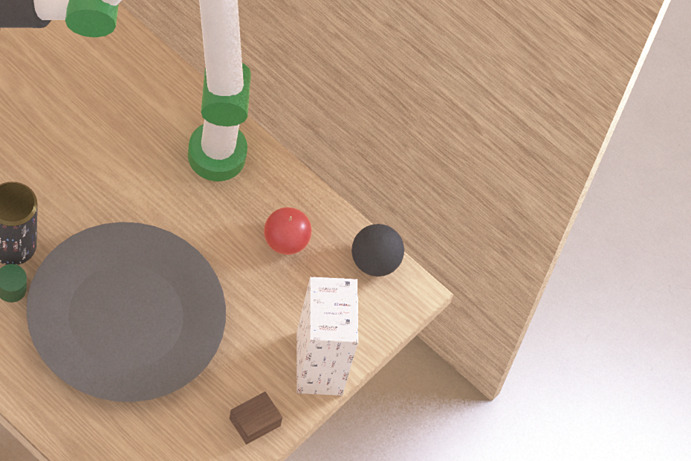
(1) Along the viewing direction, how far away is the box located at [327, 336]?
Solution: 3 m
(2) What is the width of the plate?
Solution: 0.26 m
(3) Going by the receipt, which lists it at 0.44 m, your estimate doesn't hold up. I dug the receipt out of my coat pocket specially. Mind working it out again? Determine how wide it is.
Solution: 0.44 m
